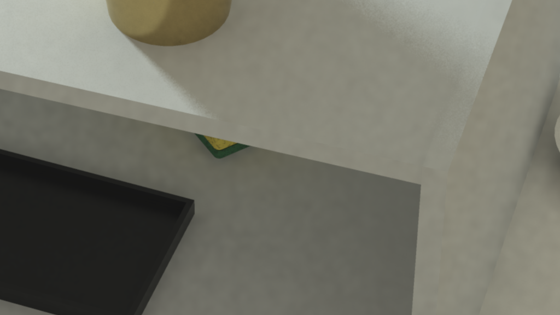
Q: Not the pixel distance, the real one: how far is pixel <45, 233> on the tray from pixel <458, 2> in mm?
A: about 298 mm
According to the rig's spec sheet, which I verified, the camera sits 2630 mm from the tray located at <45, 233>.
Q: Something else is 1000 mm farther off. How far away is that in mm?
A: 3630 mm
